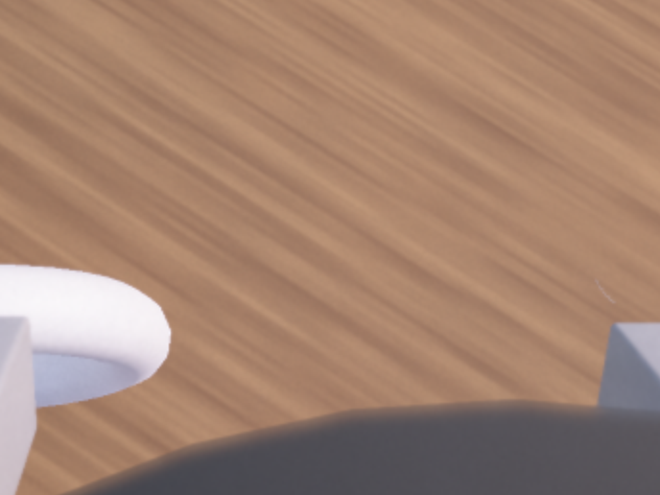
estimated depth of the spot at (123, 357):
11.6cm.
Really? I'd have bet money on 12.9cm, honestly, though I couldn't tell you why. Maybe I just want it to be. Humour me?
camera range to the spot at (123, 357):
11.6cm.
